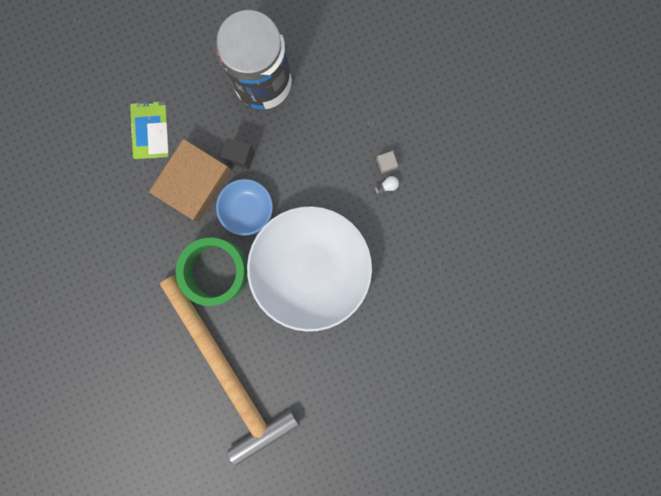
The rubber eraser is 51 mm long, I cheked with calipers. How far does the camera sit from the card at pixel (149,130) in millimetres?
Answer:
819
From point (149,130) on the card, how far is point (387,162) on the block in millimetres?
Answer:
368
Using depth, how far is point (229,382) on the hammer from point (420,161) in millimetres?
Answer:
438
